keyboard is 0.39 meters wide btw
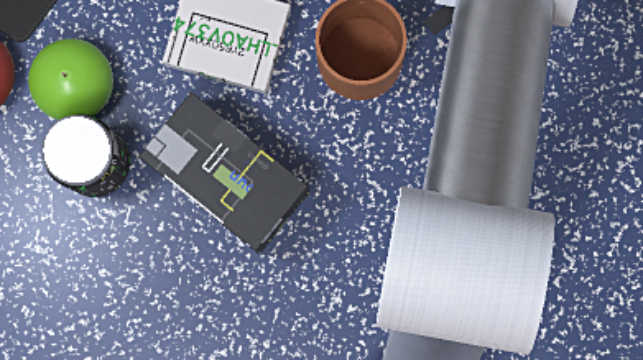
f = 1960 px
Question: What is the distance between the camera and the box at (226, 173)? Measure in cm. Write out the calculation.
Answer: True size ≈ 6.5 cm
Edges: (199, 204), (250, 141)
Size in pixels = √((250 − 199)² + (204 − 141)²) = 81 px
Distance from the camera = focal length × true size ÷ size in pixels = 1960 × 6.5 ÷ 81 = 157.3 cm
